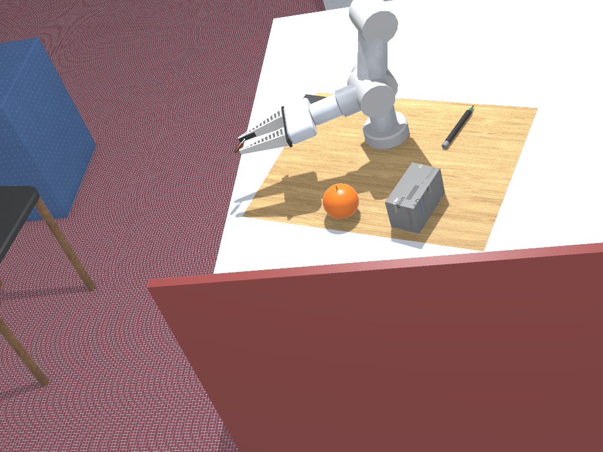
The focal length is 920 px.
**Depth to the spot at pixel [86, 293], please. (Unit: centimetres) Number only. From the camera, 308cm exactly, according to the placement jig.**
308

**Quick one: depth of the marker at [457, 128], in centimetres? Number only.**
204

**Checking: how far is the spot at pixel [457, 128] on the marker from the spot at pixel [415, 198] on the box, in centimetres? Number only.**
29

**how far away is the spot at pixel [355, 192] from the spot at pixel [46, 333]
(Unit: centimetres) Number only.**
150

